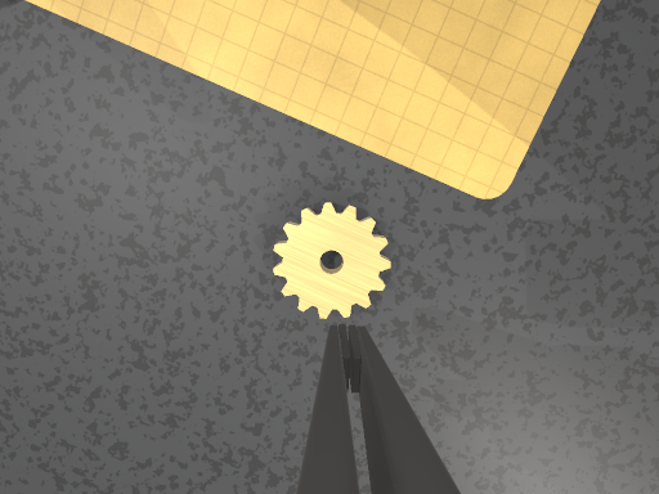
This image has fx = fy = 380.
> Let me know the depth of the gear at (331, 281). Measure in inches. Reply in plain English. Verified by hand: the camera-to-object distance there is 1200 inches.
About 7 inches, going by the photo. Is 1200 inches a typo?
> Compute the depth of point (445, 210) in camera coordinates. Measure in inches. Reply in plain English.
Maybe 7.3 inches.
